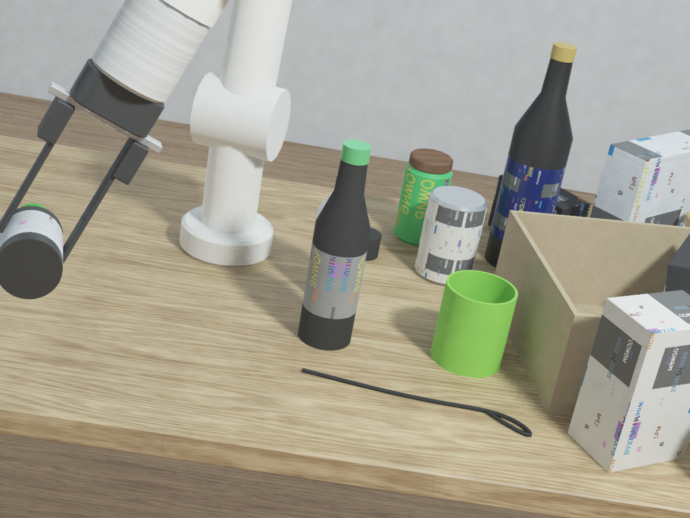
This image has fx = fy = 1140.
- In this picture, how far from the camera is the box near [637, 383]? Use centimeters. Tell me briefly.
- I'd estimate 108.4 centimeters.
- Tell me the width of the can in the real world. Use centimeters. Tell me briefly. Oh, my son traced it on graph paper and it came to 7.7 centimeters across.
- 7.7 centimeters wide.
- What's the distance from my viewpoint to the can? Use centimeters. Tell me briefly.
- 151.5 centimeters from the camera.
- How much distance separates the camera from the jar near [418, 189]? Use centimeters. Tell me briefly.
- The camera is 161.3 centimeters from the jar near [418, 189].
